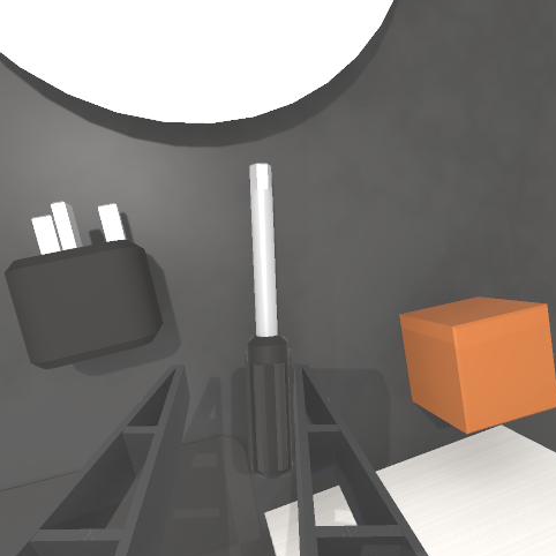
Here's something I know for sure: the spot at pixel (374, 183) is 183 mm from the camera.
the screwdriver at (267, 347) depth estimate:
157 mm
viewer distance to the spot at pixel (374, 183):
183 mm
